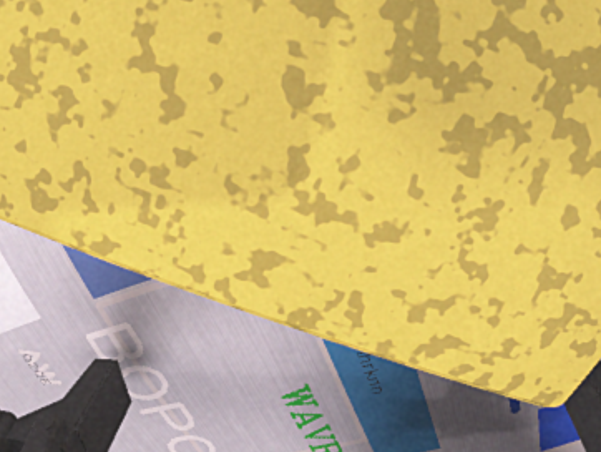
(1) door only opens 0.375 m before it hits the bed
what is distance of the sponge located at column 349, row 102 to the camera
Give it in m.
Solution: 0.045 m
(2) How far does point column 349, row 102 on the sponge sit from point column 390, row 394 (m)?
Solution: 0.086 m
